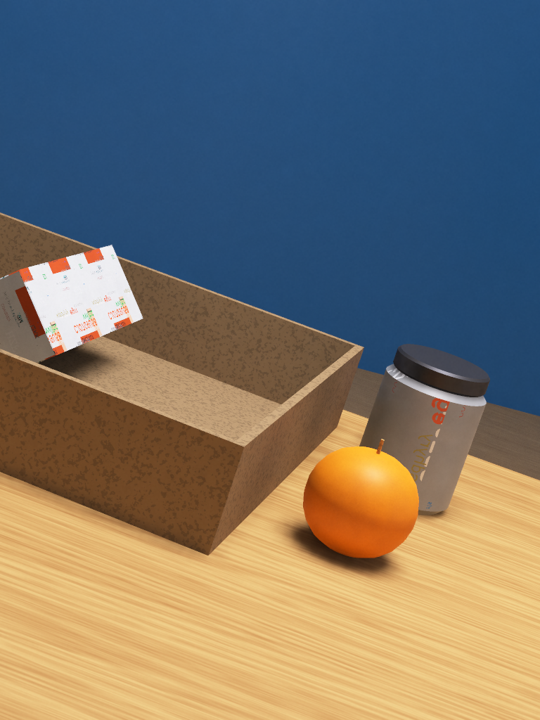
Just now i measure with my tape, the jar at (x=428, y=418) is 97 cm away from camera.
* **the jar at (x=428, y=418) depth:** 97 cm
